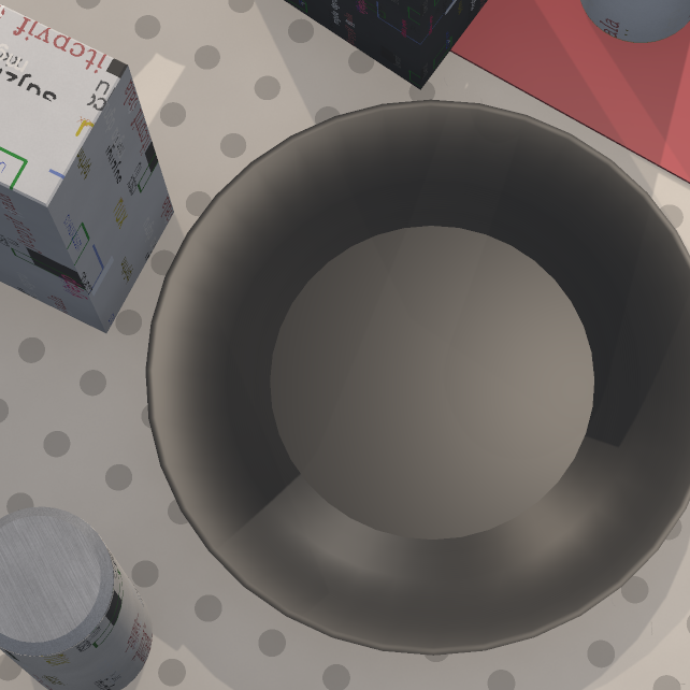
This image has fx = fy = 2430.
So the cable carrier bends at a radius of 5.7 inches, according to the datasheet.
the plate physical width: 9.1 inches
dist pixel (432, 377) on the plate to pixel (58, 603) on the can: 8.6 inches
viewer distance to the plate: 39.4 inches
